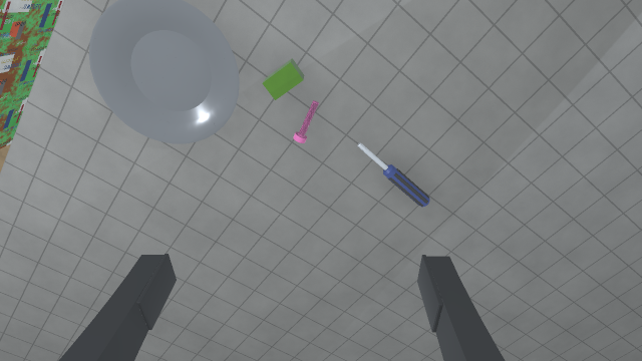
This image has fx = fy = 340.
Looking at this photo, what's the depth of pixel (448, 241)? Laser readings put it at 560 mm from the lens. Based on your figure, 560 mm.
